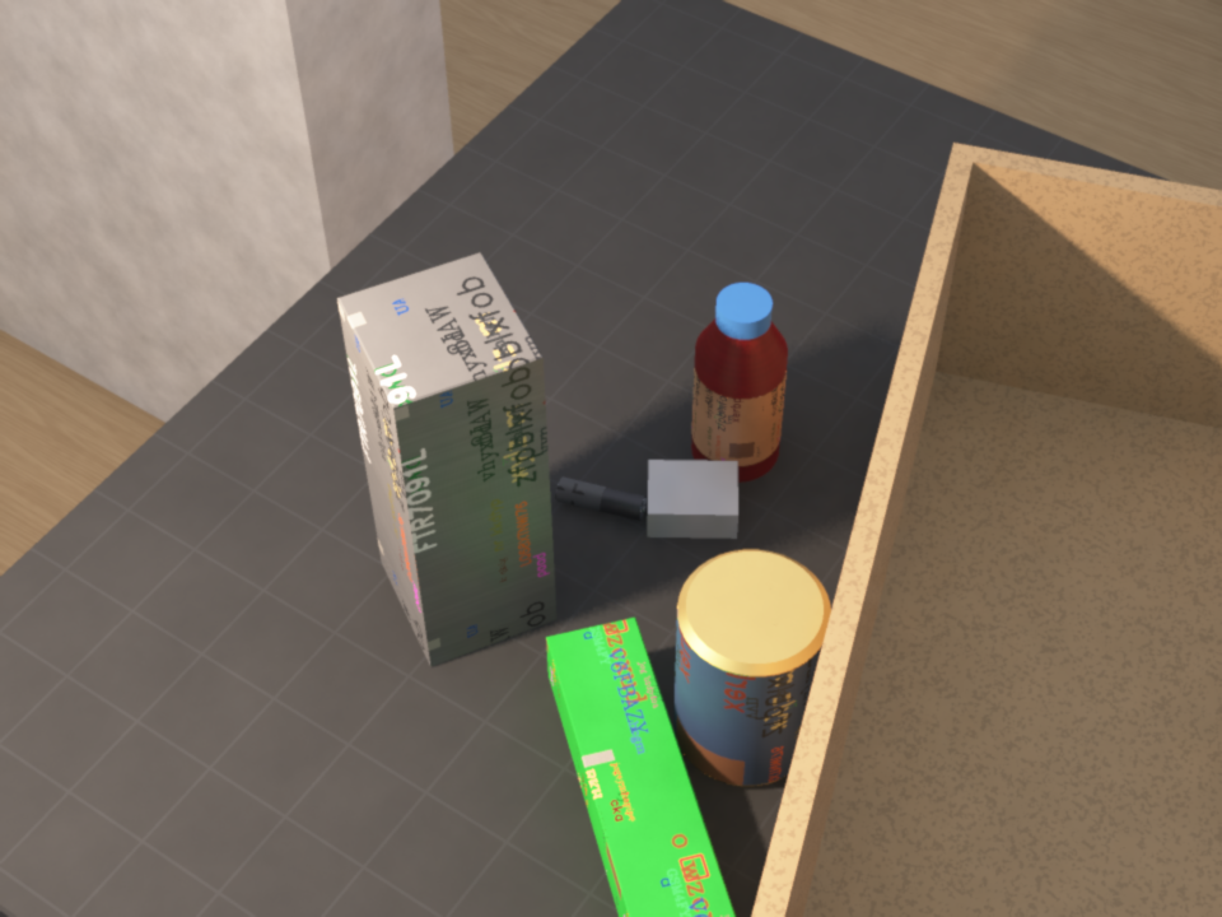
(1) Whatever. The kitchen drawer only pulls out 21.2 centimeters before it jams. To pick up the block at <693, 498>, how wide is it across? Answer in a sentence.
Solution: Measured across, the block at <693, 498> comes to 5 centimeters.
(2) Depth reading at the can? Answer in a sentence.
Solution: Relative to the camera, the can sits at a depth of 90.9 centimeters.
